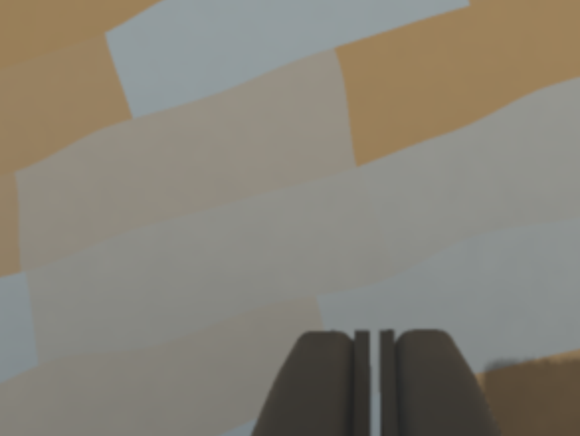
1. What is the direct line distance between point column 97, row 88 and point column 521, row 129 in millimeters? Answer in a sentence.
The 3D distance between point column 97, row 88 and point column 521, row 129 comes to 83 mm.
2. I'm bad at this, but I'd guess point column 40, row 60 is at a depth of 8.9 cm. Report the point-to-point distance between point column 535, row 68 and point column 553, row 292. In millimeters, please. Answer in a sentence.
In the real scene, point column 535, row 68 and point column 553, row 292 are separated by 40 mm, point to point.
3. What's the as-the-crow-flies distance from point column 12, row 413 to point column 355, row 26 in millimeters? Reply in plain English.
Straight-line distance, point column 12, row 413 to point column 355, row 26: 98 mm.
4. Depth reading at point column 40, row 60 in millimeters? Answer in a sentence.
Relative to the camera, point column 40, row 60 sits at a depth of 200 mm.
